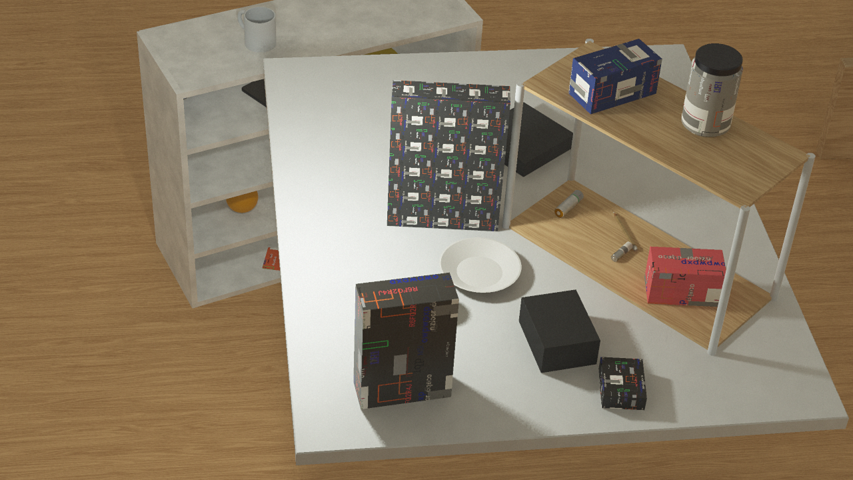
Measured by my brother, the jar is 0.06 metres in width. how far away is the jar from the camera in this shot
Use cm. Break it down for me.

Physical span = 6.0 cm (your figure)
Edge pixels: (688, 85), (737, 95)
Span in the image = √((737 - 688)² + (95 - 85)²) = 50 px
Focal length ≈ 1550 px
Depth = focal length · physical span / span in the image = 1550 · 6.0 / 50 = 186.0 cm
